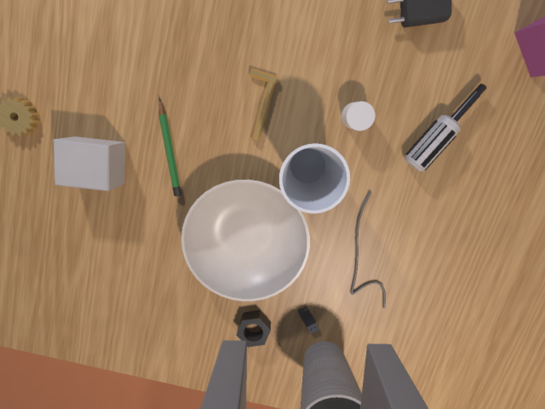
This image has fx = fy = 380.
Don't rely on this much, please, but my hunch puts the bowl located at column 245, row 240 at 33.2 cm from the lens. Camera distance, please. 46.2 cm
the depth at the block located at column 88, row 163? 40 cm
